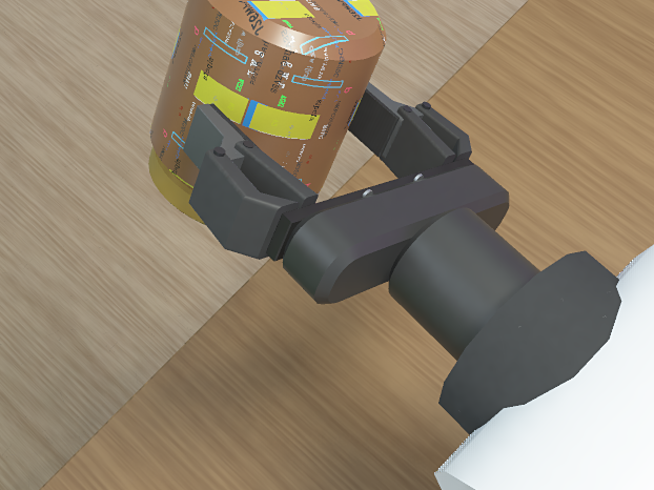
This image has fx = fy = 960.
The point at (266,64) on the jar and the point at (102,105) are 128.9 cm apart.
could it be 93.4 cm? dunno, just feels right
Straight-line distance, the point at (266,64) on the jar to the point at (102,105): 128.9 cm.
